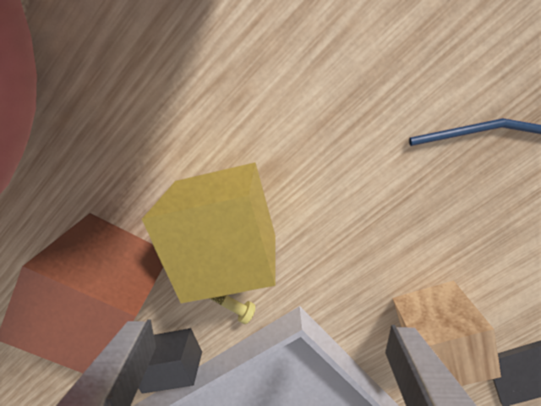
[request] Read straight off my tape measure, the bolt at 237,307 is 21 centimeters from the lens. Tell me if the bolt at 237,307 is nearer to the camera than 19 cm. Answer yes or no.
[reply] No
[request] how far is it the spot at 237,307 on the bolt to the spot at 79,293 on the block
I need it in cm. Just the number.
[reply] 9.8
